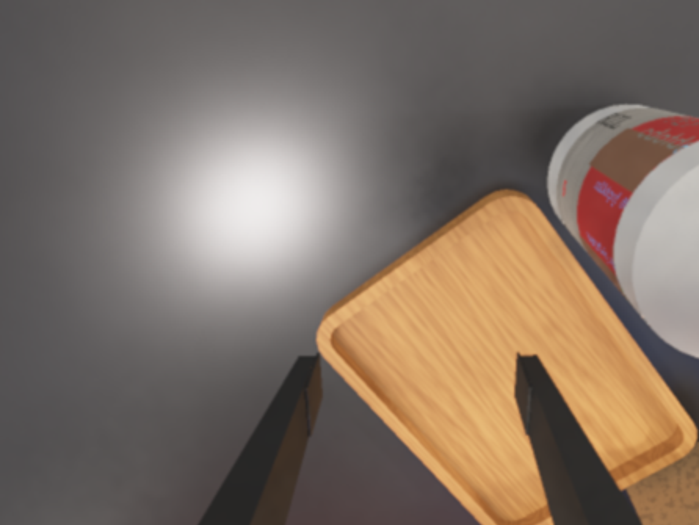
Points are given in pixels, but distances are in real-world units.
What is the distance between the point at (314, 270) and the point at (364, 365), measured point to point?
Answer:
0.054 meters
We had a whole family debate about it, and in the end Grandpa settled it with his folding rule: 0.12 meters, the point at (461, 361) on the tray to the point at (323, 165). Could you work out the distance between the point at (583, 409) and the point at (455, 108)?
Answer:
0.17 meters
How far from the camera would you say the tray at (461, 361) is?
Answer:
0.256 meters
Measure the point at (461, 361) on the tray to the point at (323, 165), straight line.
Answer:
0.12 meters
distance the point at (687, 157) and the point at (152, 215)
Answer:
0.223 meters
